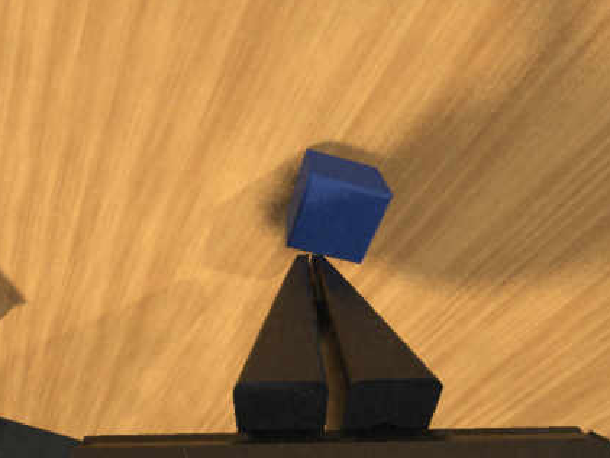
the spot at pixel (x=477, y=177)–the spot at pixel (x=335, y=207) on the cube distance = 6.4 centimeters.
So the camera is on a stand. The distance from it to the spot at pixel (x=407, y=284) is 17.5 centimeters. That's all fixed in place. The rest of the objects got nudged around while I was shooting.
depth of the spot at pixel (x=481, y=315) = 18.6 centimeters.
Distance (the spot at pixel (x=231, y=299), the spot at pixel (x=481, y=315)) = 12.5 centimeters.
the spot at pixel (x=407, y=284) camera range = 17.5 centimeters.
